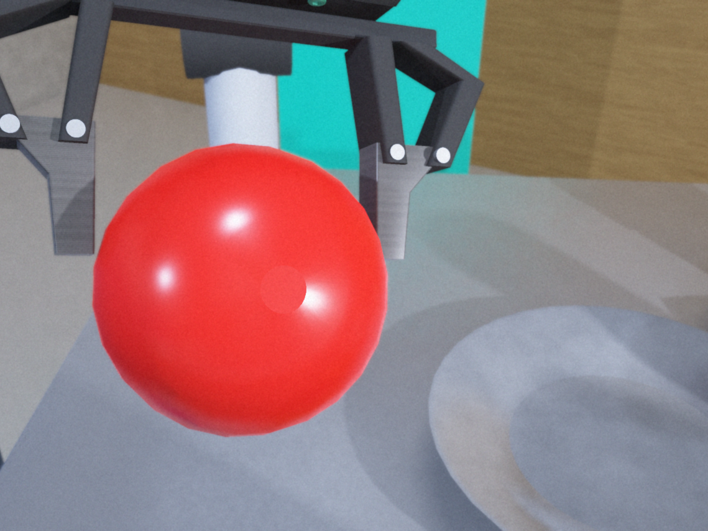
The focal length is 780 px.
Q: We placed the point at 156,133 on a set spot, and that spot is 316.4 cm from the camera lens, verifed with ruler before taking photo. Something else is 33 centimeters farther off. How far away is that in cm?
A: 349.4 centimeters
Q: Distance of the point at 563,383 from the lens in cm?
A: 47.3 centimeters
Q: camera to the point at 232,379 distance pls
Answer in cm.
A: 18.1 centimeters
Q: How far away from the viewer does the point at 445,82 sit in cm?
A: 24.3 centimeters
